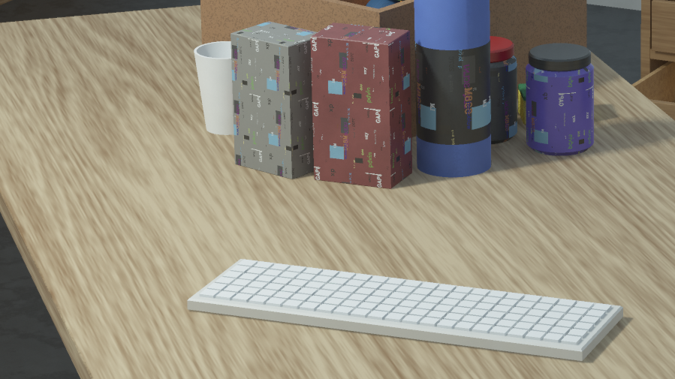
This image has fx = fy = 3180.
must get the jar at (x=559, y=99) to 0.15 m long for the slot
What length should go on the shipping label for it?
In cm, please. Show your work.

Distance from the camera ~ 379.6 cm
Edge pixels: (559, 43), (559, 155)
Span in pixels = 155 - 43 = 112 px
Real span = distance from the camera * span in pixels / focal length = 379.6 * 112 / 3180 = 13.4 cm
